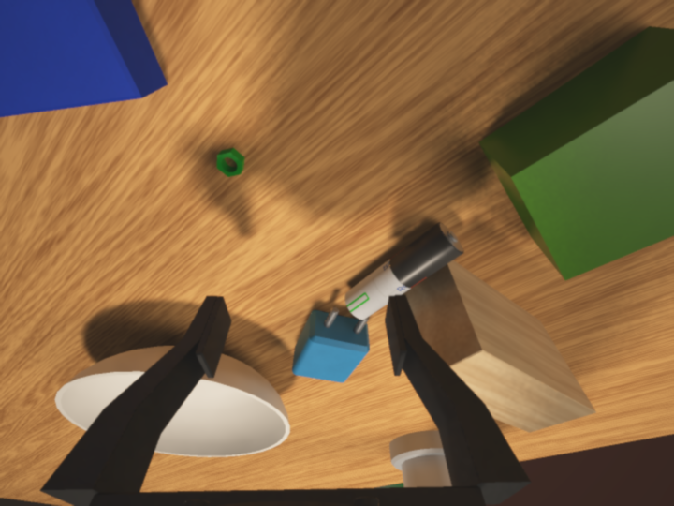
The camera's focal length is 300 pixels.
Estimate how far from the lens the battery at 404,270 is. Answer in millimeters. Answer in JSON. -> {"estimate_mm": 143}
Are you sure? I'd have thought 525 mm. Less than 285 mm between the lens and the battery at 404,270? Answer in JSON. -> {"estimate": true}
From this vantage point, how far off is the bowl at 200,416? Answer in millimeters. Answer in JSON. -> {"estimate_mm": 268}
